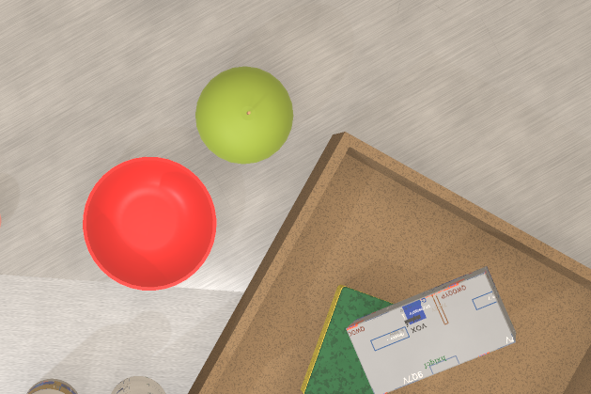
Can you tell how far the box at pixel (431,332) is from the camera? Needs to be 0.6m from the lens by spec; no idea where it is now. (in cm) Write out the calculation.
Real size: about 6.4 cm
Edges: (416, 294), (446, 368)
Apparent size = sqrt((446 - 416)^2 + (368 - 294)^2) = 80 px
Focal length: about 1500 px
Depth = focal length * real size / apparent size = 1500 * 6.4 / 80 = 120.0 cm
